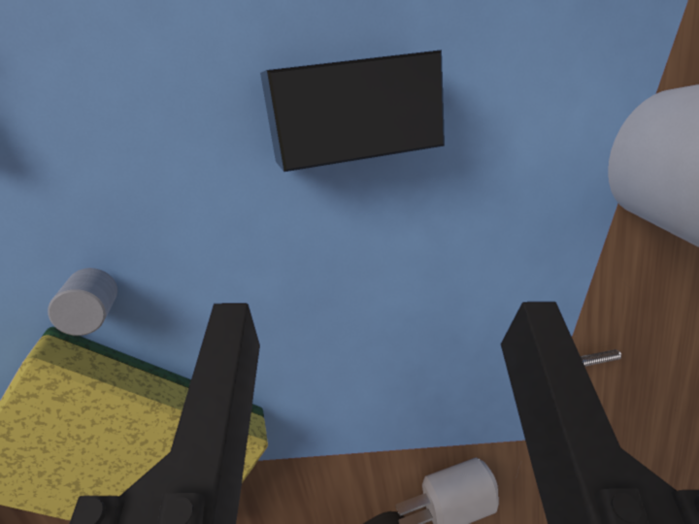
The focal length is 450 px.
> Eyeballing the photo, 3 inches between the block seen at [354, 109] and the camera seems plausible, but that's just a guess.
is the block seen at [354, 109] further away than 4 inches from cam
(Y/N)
Y.
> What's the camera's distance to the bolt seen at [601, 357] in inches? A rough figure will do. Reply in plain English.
The range from the camera to the bolt seen at [601, 357] is 10 inches.
